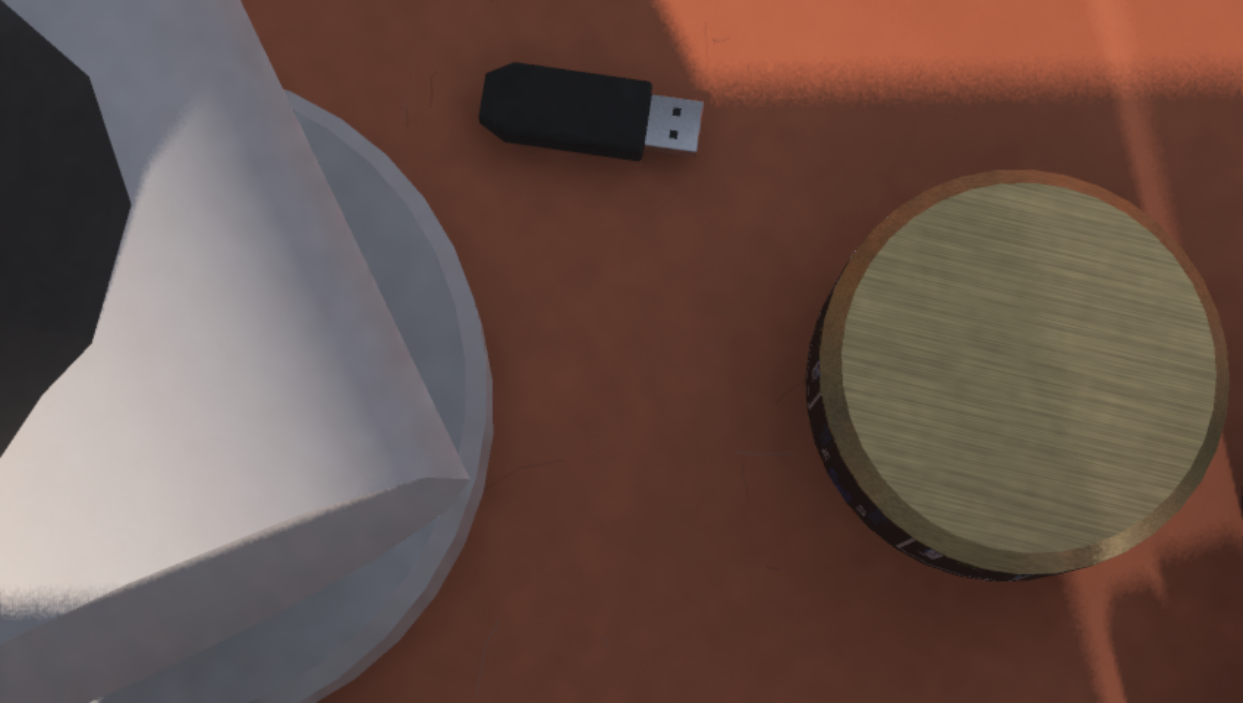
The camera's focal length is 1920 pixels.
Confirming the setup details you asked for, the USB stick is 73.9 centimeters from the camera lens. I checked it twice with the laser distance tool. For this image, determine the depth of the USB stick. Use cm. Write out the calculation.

Depth = 73.9 cm, as given
There's nothing to calculate: the depth is 73.9 cm.
